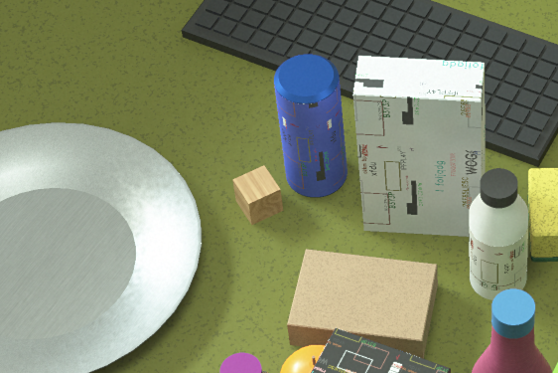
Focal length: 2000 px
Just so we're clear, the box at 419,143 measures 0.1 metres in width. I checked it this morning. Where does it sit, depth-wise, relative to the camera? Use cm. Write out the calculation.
Physical span = 10.0 cm (as stated)
Edge pixels: (357, 146), (484, 146)
Apparent span = 484 − 357 = 127 px
Depth = focal length × physical span / apparent span = 2000 × 10.0 / 127 = 157.5 cm
